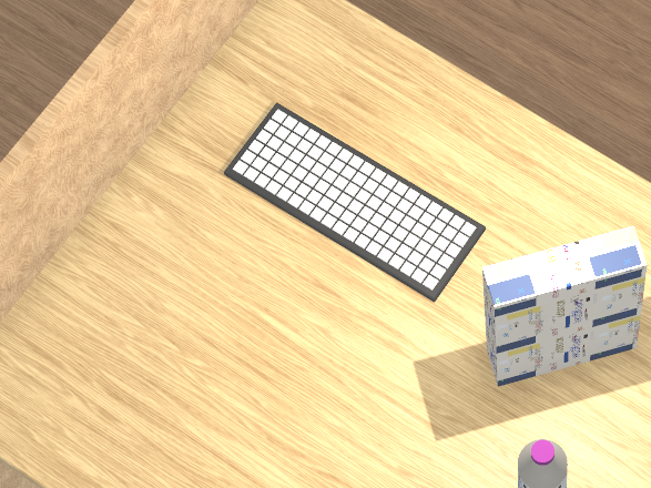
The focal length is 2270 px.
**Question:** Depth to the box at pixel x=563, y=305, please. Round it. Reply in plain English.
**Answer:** About 2.9 meters.

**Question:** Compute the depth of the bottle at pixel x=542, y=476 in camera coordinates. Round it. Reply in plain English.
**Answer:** Maybe 2.9 meters.

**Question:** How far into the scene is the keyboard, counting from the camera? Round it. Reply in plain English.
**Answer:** Estimated at 3.2 meters.

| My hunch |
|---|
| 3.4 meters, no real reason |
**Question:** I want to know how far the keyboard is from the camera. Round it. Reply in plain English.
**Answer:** Close to 3.2 meters.

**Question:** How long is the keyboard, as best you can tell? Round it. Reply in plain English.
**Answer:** I'd put the keyboard at 0.4 meters.

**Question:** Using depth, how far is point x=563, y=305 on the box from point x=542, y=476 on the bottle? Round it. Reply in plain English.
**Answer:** Somewhere around 0.2 meters.

